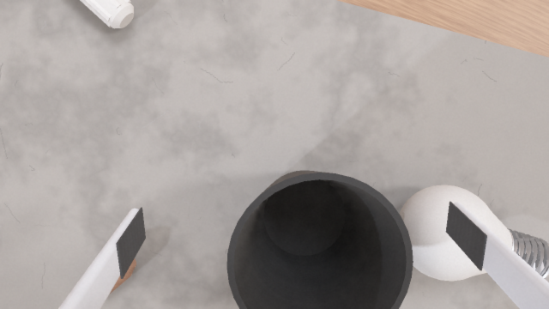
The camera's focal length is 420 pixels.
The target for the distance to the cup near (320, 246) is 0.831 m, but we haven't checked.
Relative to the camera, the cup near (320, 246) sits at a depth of 0.261 m.
